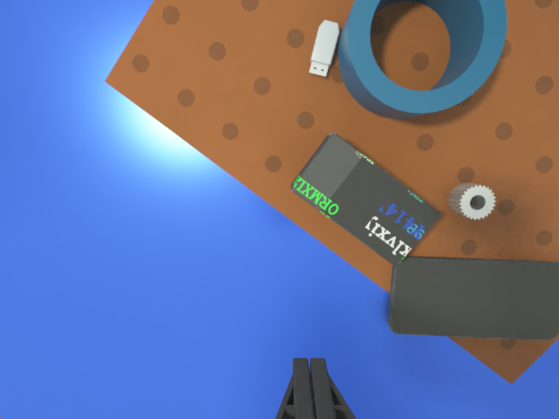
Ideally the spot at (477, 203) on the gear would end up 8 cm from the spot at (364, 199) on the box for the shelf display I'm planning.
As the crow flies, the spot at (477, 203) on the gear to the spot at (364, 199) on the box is 11 cm.
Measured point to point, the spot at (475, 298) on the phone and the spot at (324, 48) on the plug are 25 cm apart.
